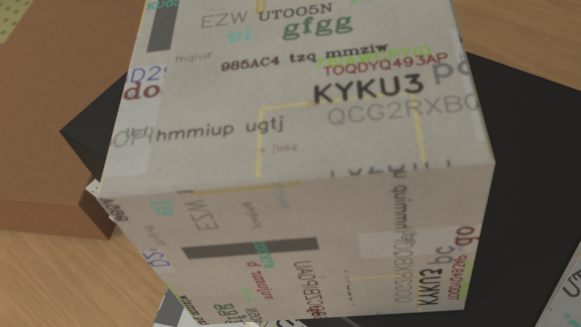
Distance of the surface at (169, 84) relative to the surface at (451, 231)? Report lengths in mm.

67 millimetres

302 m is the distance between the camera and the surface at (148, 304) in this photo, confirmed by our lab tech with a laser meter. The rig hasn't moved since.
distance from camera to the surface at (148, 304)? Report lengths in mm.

Roughly 302 millimetres. The 302 m figure must have the wrong number or unit.

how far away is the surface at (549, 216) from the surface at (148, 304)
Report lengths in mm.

215 millimetres

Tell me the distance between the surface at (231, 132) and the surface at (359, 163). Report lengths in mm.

26 millimetres

